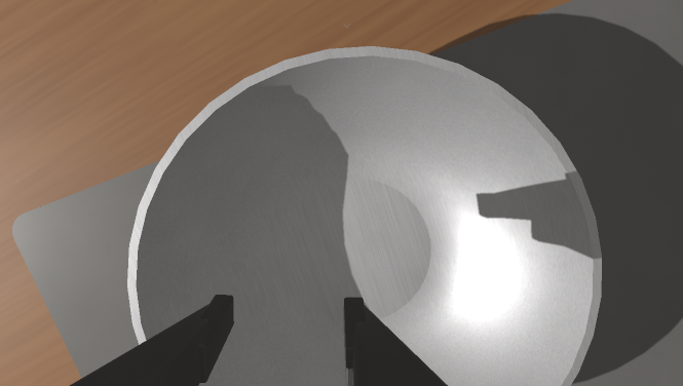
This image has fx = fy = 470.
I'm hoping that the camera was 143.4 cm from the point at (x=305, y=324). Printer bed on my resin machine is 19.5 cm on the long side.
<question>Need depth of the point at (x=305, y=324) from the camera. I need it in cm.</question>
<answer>Around 21.2 cm.</answer>
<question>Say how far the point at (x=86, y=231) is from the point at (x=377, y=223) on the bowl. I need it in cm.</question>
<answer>Around 13.1 cm.</answer>
